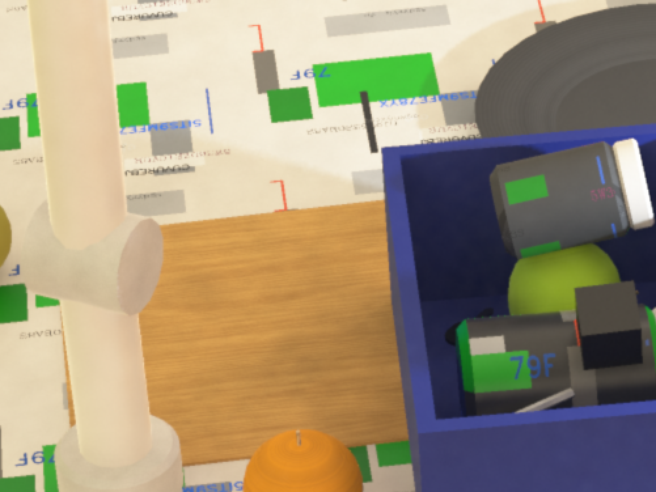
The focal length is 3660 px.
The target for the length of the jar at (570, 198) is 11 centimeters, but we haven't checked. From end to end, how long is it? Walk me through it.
Depth ≈ 227.2 cm
Endpoints: (496, 214), (644, 181)
Size in the image = sqrt((644 - 496)^2 + (214 - 181)^2) = 152 px
True size = depth * size in the image / focal length = 227.2 * 152 / 3660 = 9.4 cm
